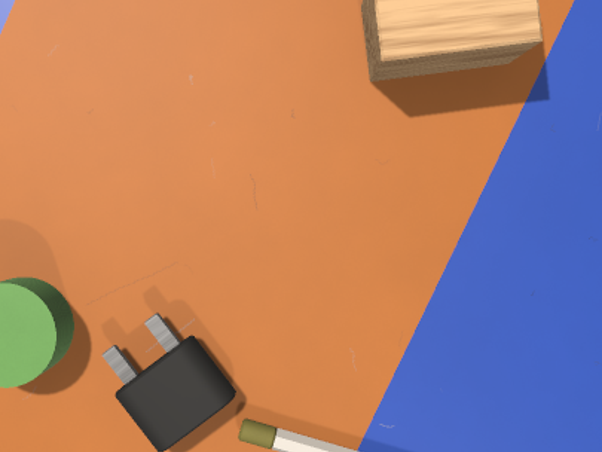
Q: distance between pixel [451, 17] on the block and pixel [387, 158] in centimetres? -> 6.9cm
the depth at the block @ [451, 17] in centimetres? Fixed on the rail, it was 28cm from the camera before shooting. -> 28cm
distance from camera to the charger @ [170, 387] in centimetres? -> 31.3cm
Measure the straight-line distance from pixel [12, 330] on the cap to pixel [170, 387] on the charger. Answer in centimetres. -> 6.6cm
